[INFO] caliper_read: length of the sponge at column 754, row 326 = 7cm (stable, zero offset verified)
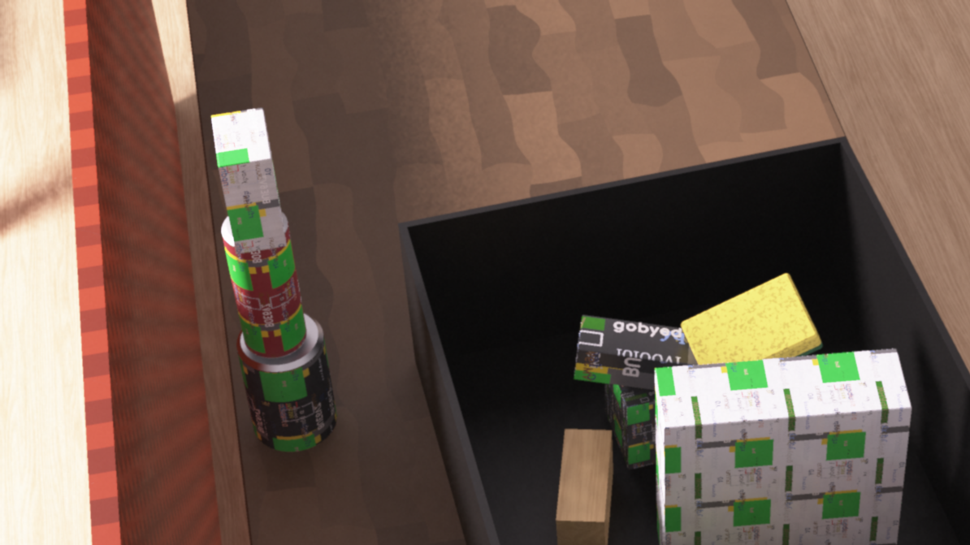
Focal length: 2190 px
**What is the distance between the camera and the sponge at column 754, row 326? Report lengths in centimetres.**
128cm

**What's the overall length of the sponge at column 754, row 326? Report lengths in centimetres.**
7cm

